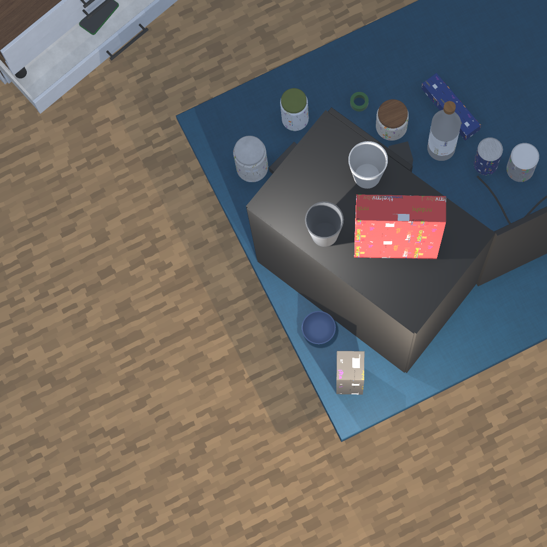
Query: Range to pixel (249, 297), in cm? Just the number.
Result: 460
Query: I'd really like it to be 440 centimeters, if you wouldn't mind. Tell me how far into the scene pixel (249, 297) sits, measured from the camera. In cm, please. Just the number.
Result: 460
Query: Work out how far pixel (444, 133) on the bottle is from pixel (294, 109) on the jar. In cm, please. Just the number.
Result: 40
